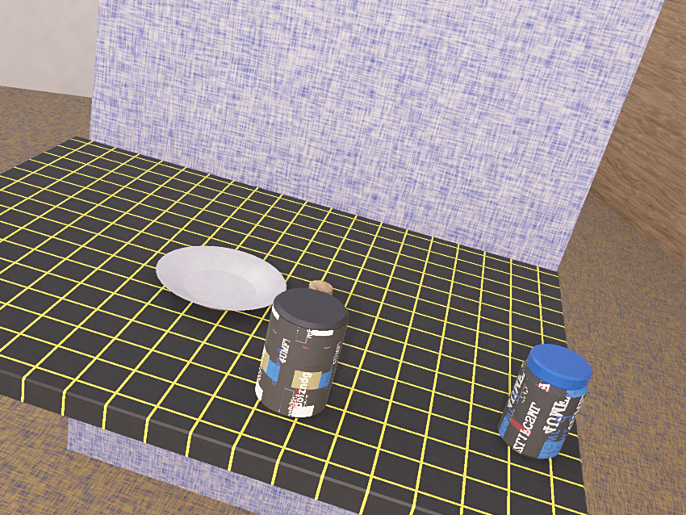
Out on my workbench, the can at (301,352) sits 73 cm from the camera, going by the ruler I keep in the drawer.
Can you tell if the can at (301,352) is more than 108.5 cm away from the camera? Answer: No
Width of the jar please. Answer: ~6.4 cm
